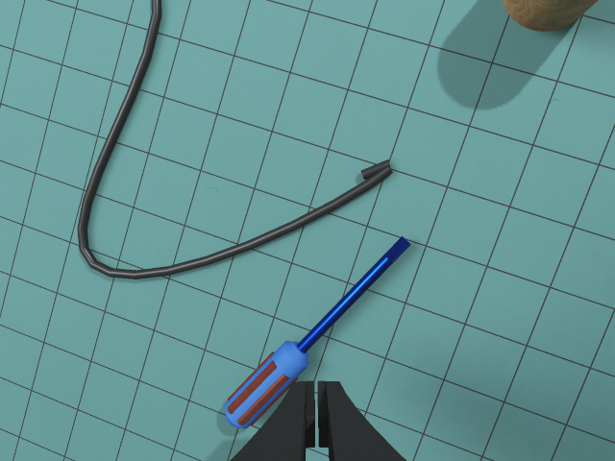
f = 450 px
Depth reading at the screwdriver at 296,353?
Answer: around 7 inches
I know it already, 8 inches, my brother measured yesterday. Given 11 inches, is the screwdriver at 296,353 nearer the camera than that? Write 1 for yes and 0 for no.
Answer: 1
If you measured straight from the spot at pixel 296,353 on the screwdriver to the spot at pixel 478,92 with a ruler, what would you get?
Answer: around 6 inches
